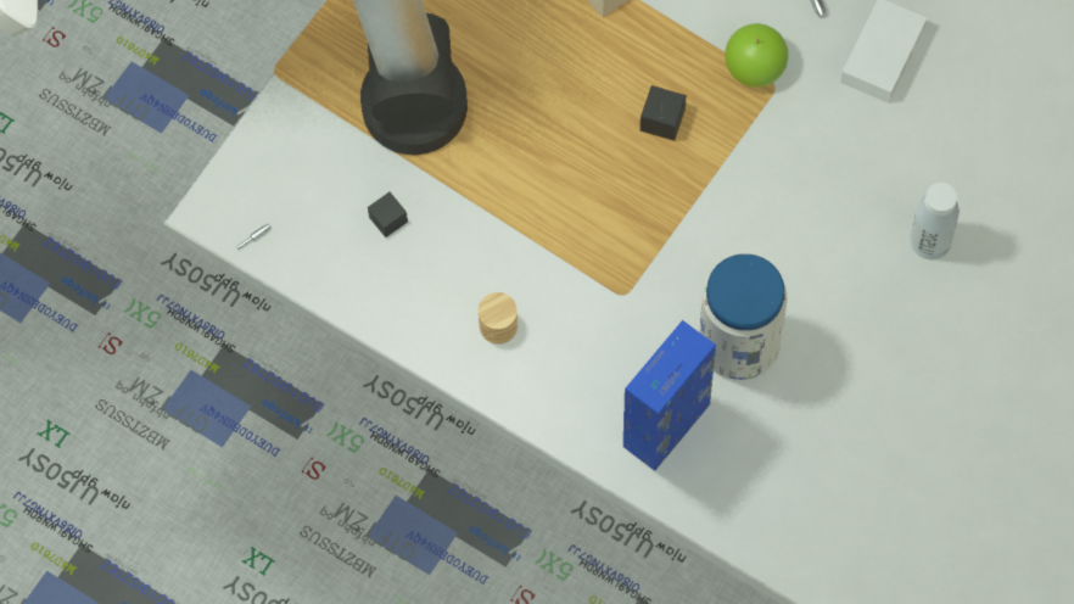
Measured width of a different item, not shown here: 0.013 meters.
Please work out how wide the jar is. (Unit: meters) 0.08 meters
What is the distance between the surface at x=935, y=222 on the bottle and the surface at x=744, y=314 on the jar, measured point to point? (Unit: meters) 0.23 meters
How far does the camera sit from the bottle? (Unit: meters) 3.46 meters
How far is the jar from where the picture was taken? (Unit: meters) 3.35 meters
